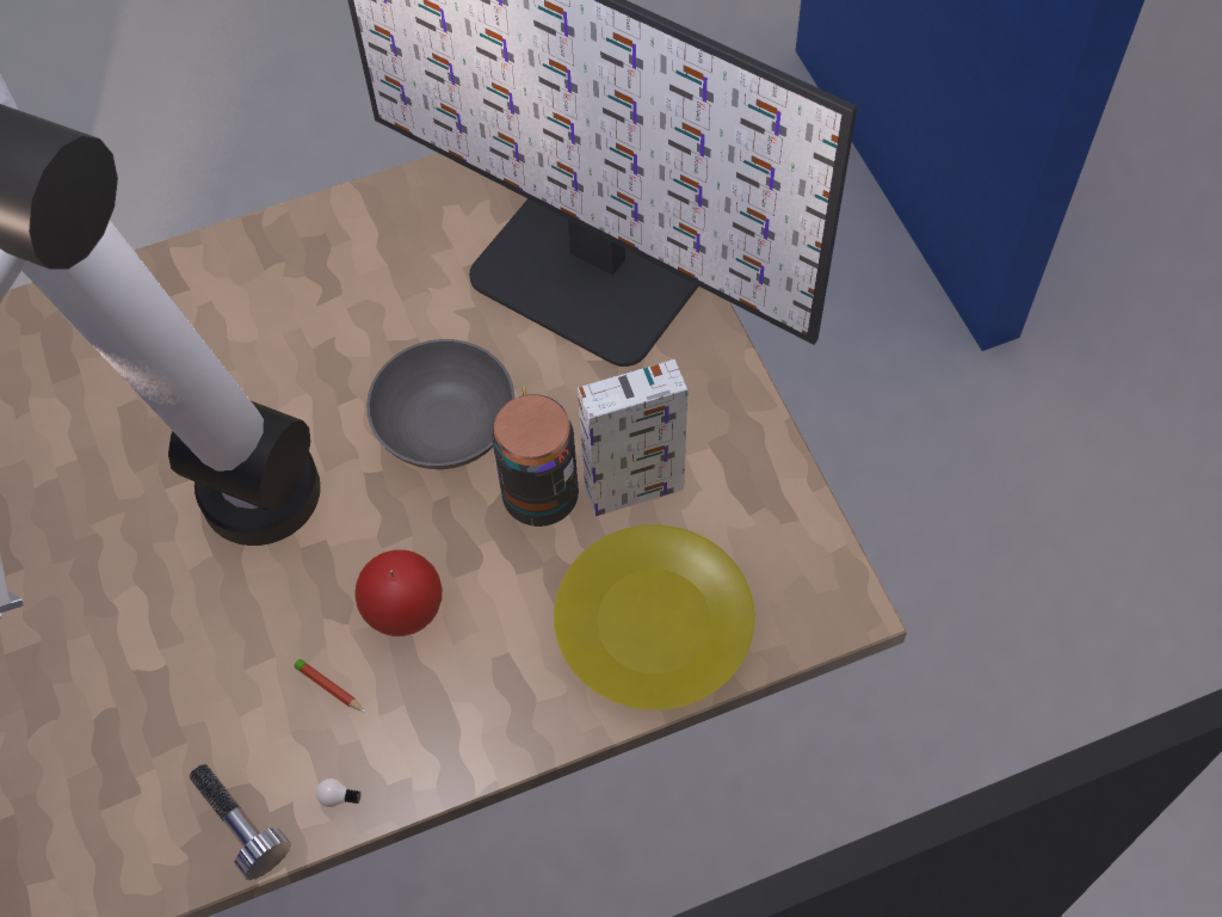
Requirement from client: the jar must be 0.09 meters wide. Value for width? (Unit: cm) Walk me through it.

Depth ≈ 144.8 cm
Endpoints: (496, 465), (574, 455)
Size in the image = √((574 - 496)² + (465 - 455)²) = 79 px
Focal length ≈ 1560 px
Physical size = depth × size in the image / focal length = 144.8 × 79 / 1560 = 7.3 cm
